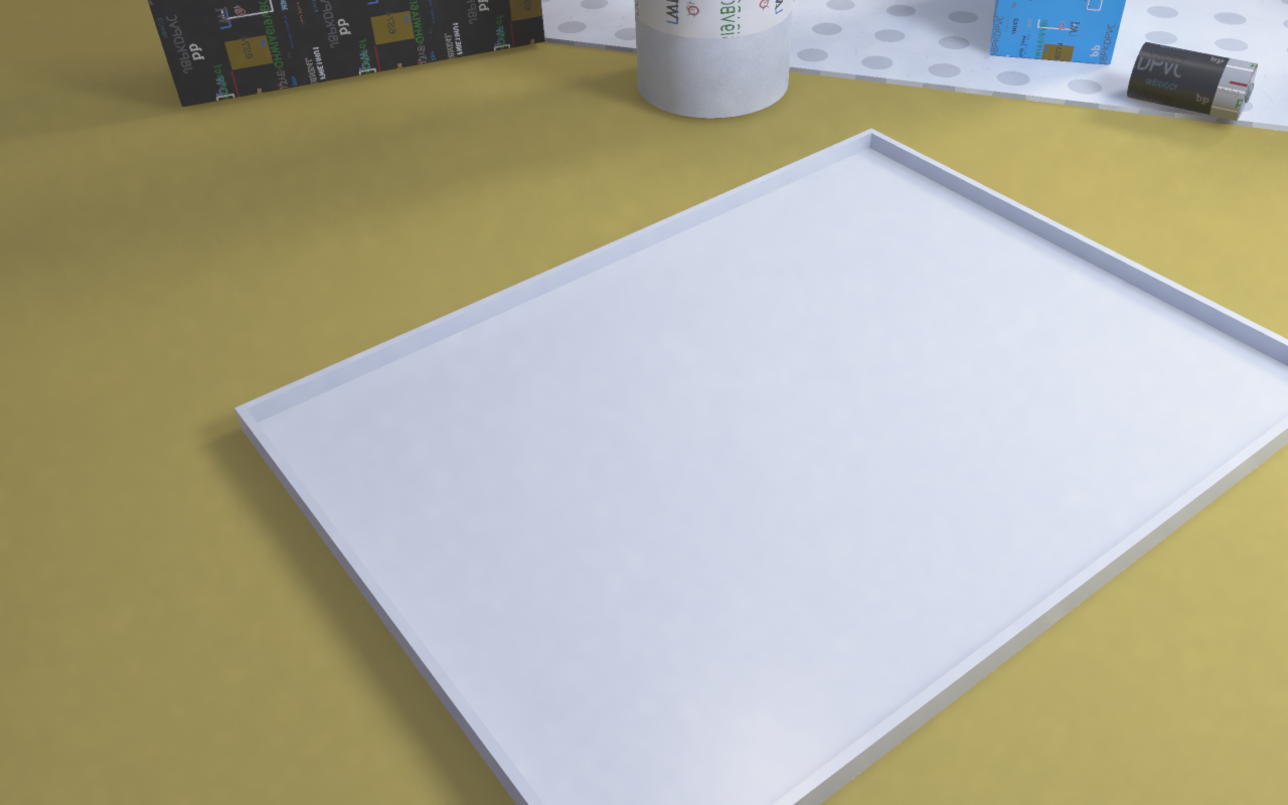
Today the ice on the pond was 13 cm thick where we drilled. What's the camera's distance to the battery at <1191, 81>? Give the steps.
True size ≈ 2.5 cm
Opposite edges: (1186, 108), (1198, 52)
Size in the image = √((1198 - 1186)² + (108 - 52)²) = 57 px
Focal length ≈ 1160 px
Depth = focal length × true size / size in the image = 1160 × 2.5 / 57 = 50.9 cm
